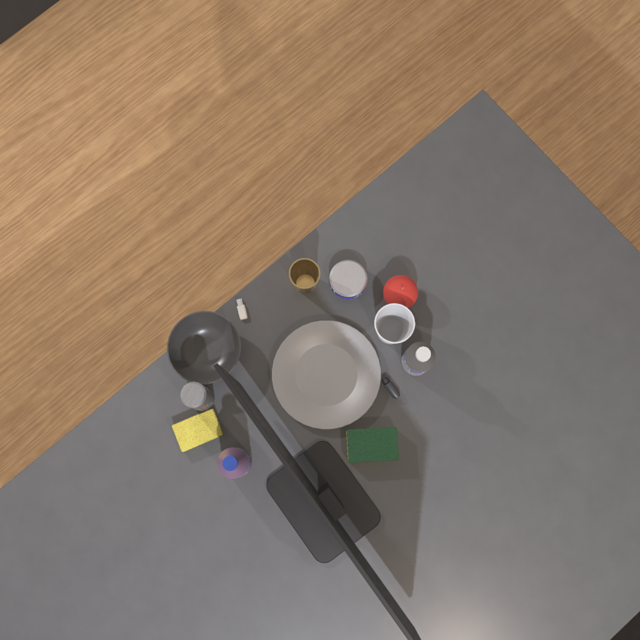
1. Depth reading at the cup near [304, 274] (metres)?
1.73 m
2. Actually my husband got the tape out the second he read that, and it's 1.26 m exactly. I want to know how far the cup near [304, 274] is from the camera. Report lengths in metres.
1.26 m
